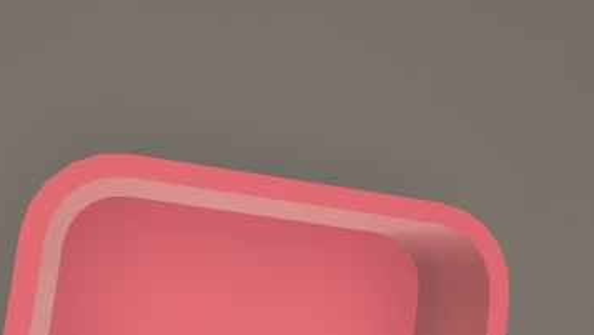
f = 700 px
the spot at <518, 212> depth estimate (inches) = 12.5
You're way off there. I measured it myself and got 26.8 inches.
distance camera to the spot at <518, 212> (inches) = 26.8
